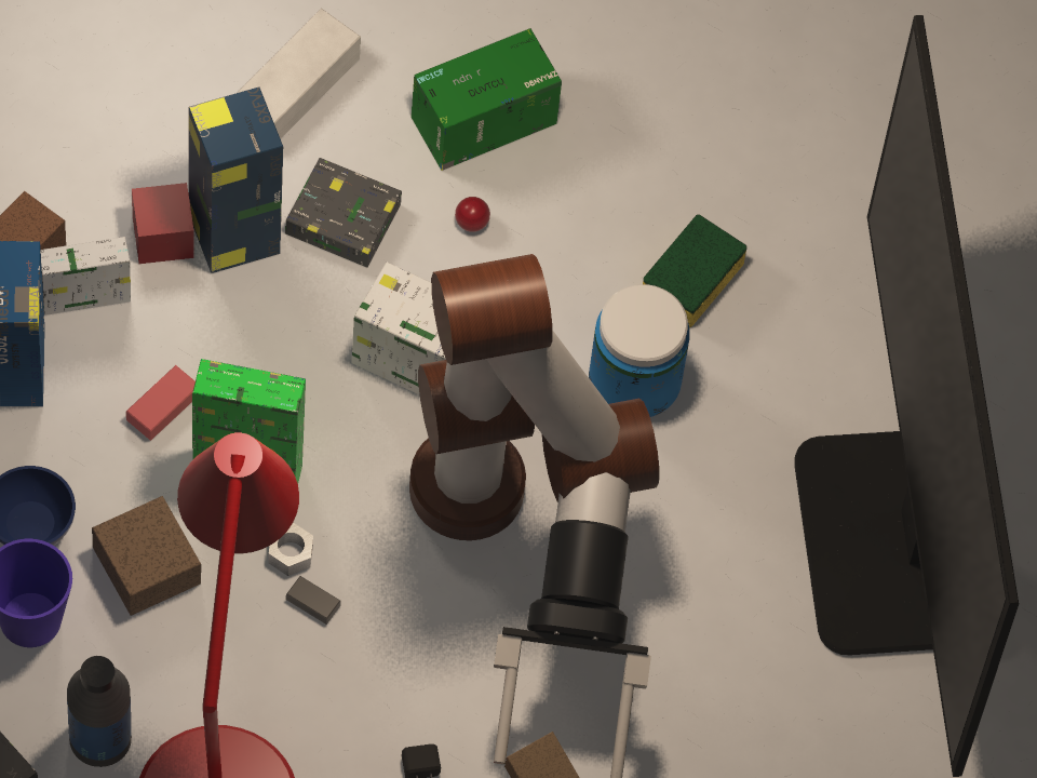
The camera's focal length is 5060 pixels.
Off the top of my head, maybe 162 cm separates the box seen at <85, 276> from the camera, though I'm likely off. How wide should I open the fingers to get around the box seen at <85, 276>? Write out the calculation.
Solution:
Distance from the camera: about 465.4 cm
Edges: (43, 282), (130, 268)
Apparent size = sqrt((130 - 43)^2 + (282 - 268)^2) = 88 px
Real size = distance from the camera * apparent size / focal length = 465.4 * 88 / 5060 = 8.1 cm
